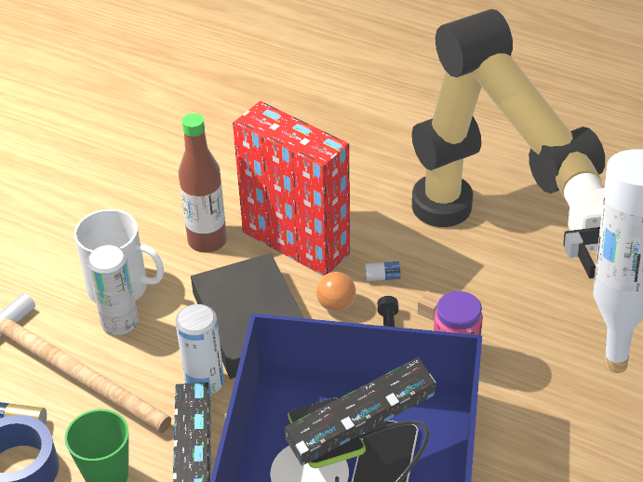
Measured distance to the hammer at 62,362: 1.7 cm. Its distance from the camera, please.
About 1.7 m, going by the photo. Is 1.7 cm a typo?

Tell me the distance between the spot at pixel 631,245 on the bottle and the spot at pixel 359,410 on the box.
About 0.38 m, straight-line.

